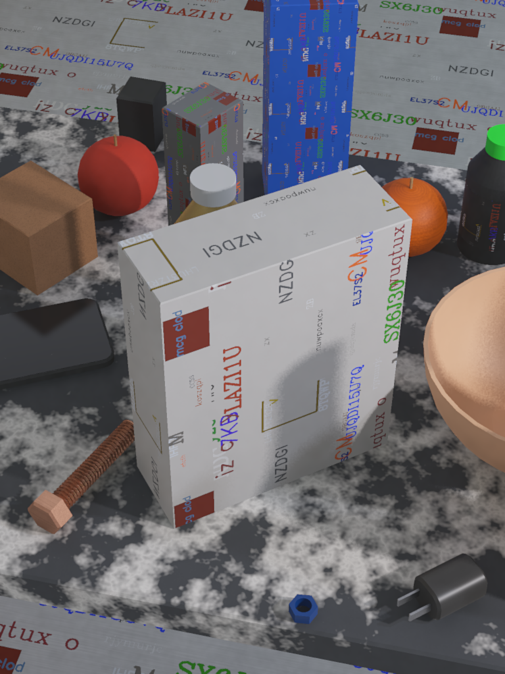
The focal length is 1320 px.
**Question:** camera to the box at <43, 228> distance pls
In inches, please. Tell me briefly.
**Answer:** Maybe 40 inches.

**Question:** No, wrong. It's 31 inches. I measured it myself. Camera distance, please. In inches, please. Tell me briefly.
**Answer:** The answer is 31 inches.

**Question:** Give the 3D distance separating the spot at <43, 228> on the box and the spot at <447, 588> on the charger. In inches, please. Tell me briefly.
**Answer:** 13 inches

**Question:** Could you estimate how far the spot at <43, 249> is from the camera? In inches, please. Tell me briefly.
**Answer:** It's 31 inches away.

